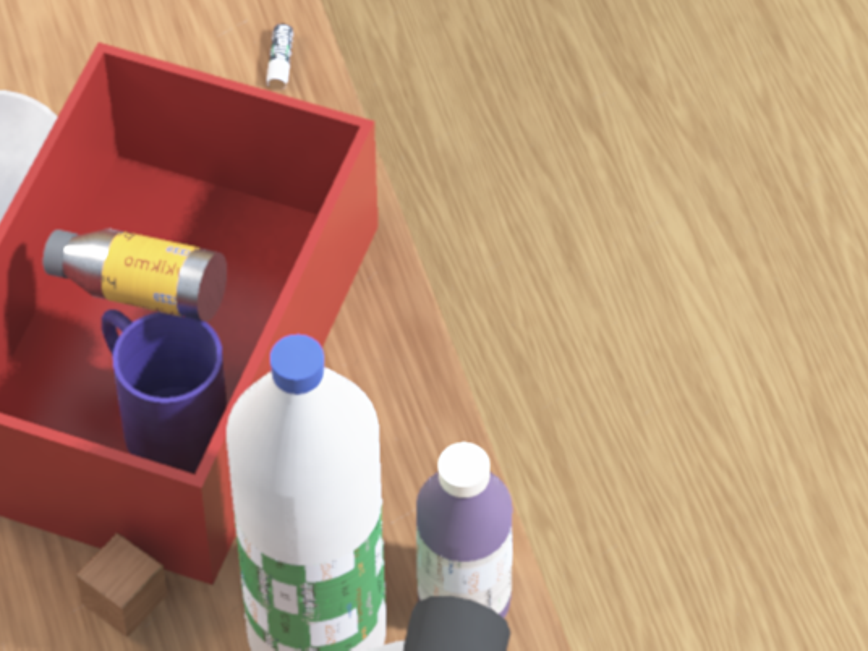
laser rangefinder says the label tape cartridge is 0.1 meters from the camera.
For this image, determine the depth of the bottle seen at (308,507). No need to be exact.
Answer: about 1.9 meters
